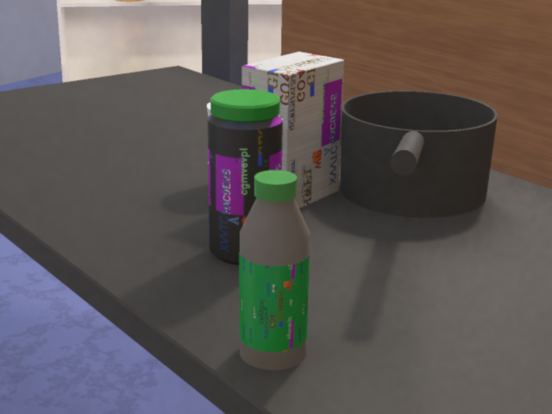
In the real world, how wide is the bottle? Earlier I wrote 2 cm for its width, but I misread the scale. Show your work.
Depth ≈ 63.6 cm
Edges: (240, 269), (309, 269)
Apparent size = 309 − 240 = 69 px
Focal length ≈ 890 px
Actual size = depth × apparent size / focal length = 63.6 × 69 / 890 = 4.9 cm
